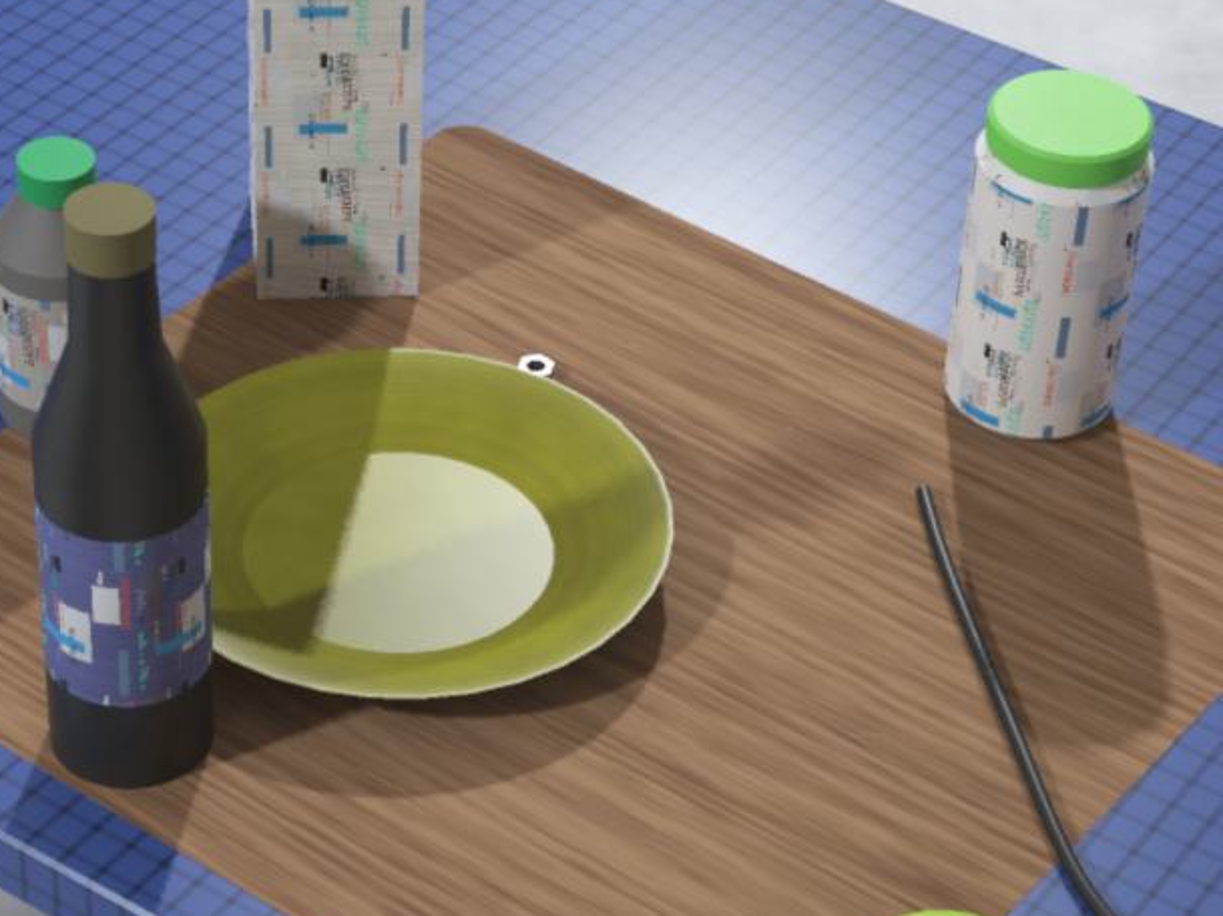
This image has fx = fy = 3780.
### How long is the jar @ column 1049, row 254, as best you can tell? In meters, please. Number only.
0.15

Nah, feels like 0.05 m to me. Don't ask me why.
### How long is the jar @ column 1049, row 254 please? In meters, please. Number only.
0.15

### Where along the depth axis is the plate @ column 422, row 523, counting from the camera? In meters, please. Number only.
1.46

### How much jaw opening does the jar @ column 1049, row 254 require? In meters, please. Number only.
0.07

